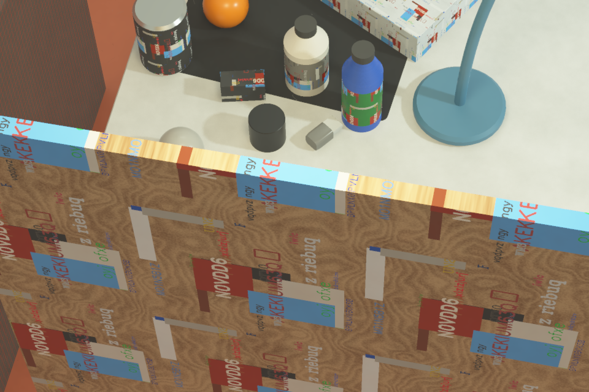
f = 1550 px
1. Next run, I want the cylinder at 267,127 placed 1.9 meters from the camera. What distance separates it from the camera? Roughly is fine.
Approx. 2.1 meters.
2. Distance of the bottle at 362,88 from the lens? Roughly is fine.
Approx. 2 meters.
